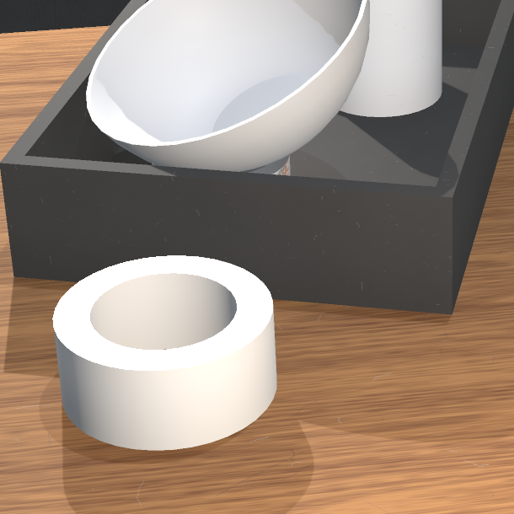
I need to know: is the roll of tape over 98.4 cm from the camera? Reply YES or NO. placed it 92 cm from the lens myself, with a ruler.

NO

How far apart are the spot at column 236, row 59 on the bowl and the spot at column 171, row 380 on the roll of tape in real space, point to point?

It comes to 32 cm.

